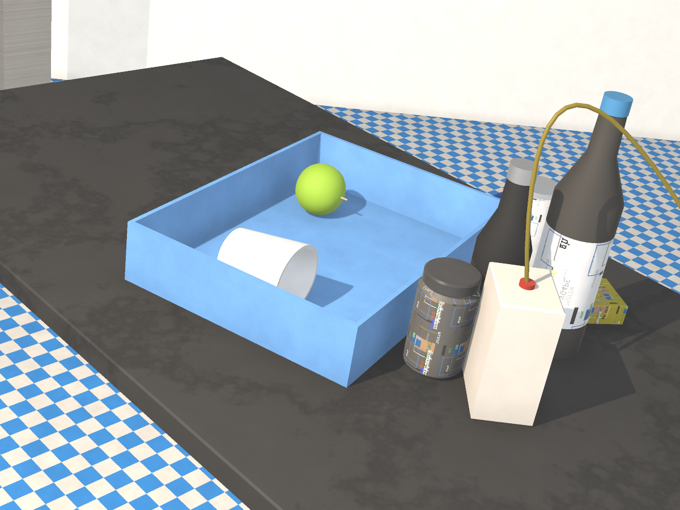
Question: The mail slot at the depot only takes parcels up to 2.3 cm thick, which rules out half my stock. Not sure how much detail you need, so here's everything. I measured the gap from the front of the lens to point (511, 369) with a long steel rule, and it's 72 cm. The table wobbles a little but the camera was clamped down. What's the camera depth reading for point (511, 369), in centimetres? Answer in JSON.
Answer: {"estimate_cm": 72}

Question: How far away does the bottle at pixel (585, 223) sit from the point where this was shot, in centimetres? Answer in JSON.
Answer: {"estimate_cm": 77}

